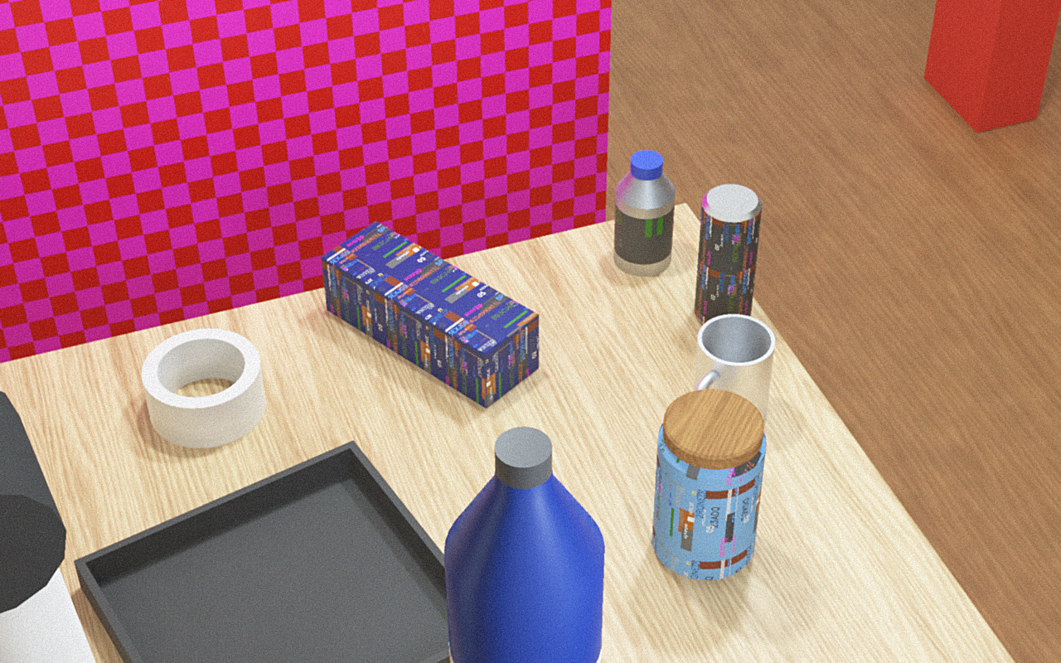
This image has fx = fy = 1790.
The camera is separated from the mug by 1.56 m.
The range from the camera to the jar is 1.34 m.
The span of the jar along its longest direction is 0.16 m.
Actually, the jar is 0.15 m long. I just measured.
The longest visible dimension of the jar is 0.15 m.
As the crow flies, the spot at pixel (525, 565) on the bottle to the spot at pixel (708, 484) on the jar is 0.42 m.
